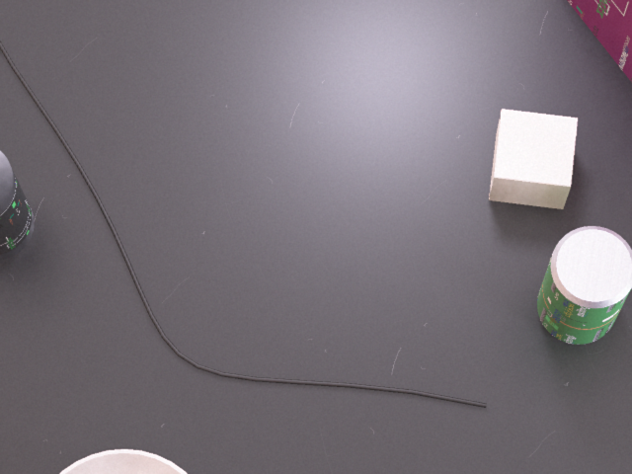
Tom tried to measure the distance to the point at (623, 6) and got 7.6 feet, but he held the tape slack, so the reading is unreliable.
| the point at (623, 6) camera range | 5.4 feet |
